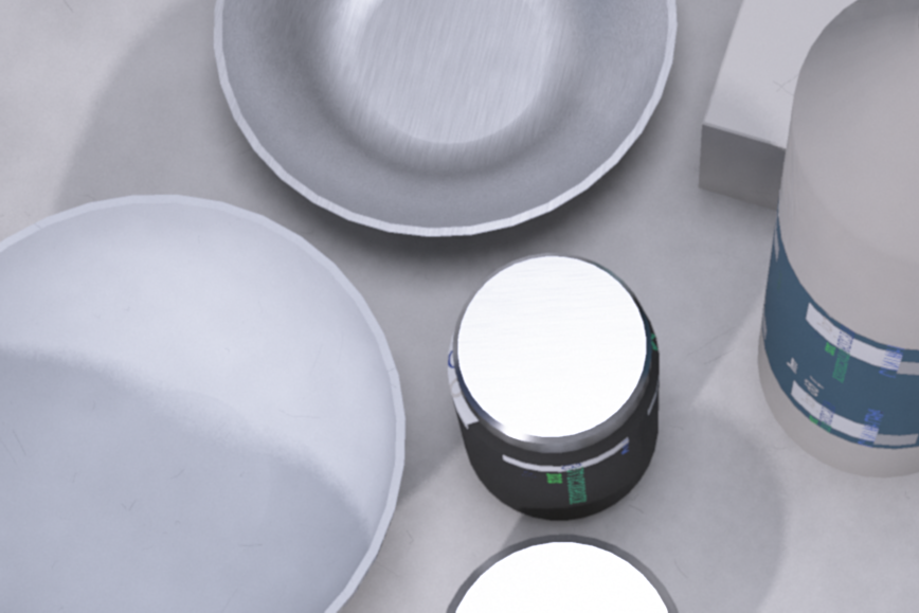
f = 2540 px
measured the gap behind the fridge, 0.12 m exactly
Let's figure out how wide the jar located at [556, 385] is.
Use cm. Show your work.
Depth ≈ 83.4 cm
Opposite edges: (450, 386), (659, 386)
Size in the image = 659 - 450 = 209 px
True size = depth * size in the image / focal length = 83.4 * 209 / 2540 = 6.9 cm
